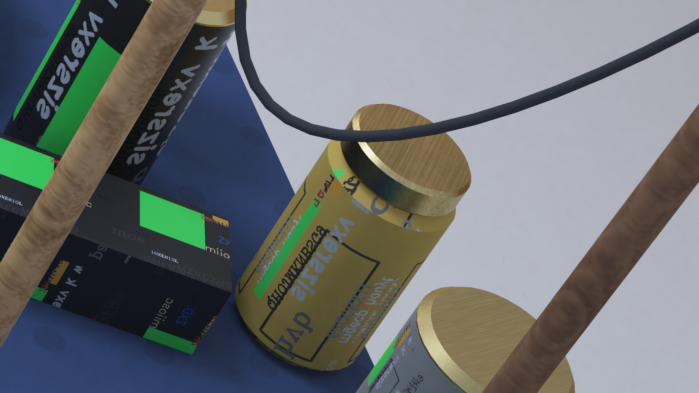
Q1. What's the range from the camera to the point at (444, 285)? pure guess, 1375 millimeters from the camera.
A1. 2435 millimeters.

